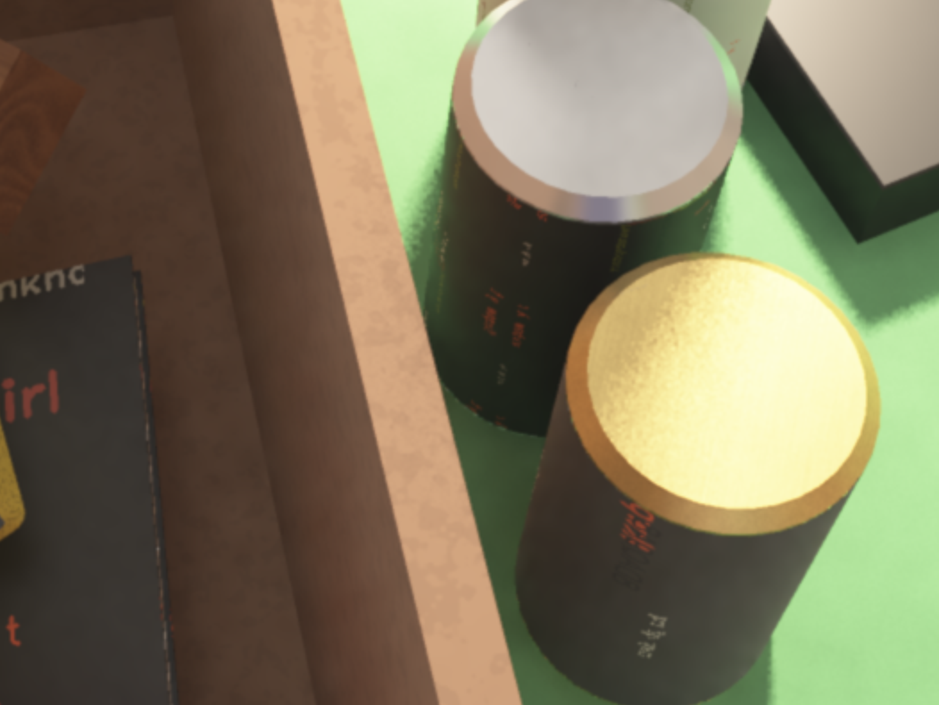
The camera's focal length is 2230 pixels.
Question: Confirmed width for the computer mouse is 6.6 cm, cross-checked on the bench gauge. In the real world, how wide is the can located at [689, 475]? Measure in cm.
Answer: 6.4

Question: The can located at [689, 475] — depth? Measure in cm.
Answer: 45.7

